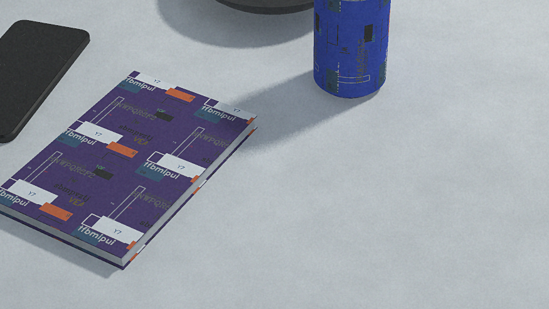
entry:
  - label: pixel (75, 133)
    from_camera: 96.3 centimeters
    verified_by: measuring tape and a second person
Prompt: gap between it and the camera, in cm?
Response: 96.3 centimeters

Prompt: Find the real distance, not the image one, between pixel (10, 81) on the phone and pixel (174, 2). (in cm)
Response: around 21.3 centimeters

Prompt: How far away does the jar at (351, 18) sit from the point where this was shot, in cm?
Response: around 95 centimeters

